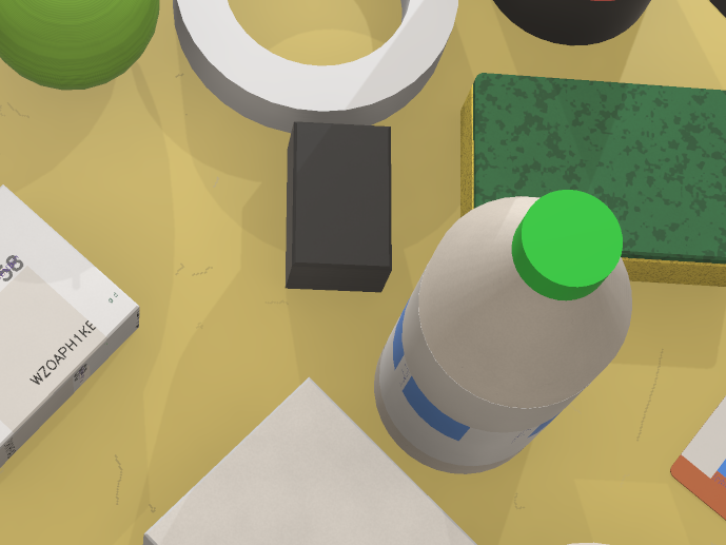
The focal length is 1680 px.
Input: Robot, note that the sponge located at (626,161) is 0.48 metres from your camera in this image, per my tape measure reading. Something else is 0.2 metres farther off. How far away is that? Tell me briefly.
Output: Going by the figure you gave, it's 0.68 metres.
